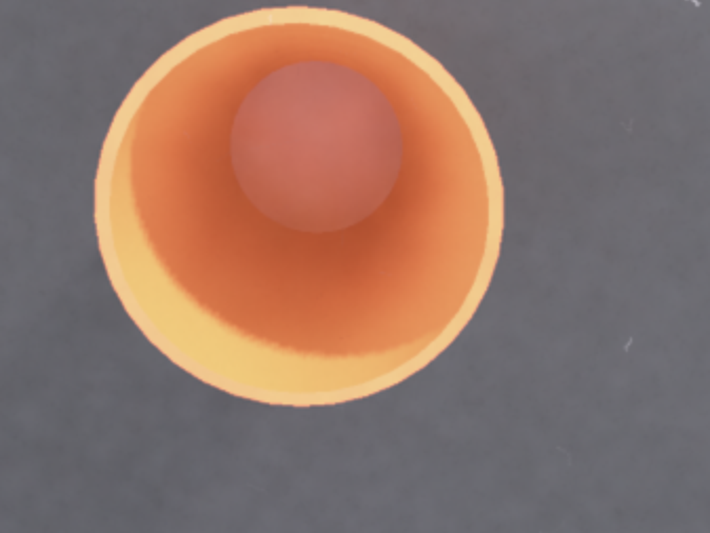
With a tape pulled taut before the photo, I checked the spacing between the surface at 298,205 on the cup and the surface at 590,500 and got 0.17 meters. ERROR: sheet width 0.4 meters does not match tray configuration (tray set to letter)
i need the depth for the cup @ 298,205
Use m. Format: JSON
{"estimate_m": 0.32}
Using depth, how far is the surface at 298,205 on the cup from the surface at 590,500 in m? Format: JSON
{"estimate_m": 0.17}
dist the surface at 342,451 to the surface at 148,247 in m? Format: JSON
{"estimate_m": 0.15}
